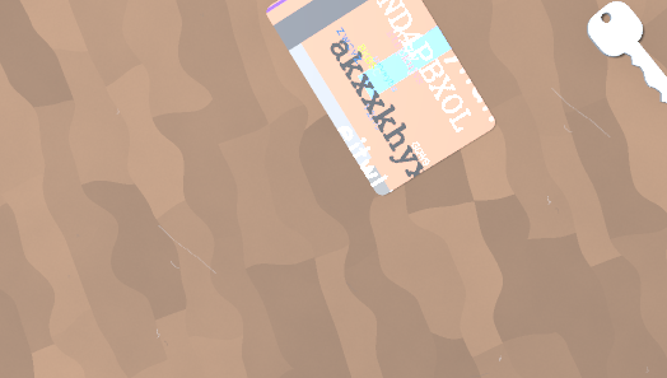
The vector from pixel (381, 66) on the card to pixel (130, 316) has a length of 140 mm.
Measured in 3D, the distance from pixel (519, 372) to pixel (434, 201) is 75 mm.
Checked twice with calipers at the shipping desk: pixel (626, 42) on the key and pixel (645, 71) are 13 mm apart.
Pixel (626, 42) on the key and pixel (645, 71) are 13 mm apart.
